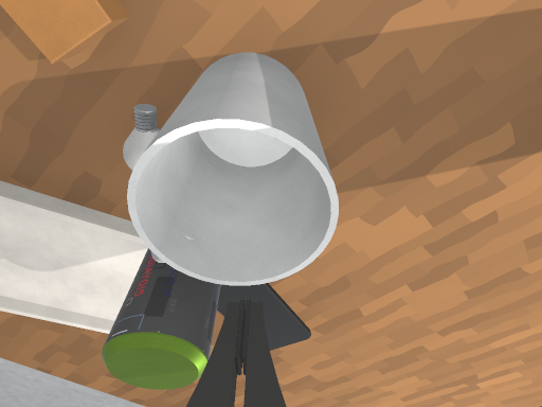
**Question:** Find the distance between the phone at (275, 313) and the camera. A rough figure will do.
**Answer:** Maybe 34 centimeters.

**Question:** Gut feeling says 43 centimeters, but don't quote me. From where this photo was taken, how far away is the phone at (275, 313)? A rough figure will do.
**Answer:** The phone at (275, 313) sits about 34 centimeters away.

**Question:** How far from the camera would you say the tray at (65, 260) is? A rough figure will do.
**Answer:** Looks like 29 centimeters.

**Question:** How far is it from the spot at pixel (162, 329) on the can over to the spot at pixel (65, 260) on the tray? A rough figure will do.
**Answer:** My estimate is 21 centimeters.

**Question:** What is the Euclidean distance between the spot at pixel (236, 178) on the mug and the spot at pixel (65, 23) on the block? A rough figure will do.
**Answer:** Looks like 13 centimeters.

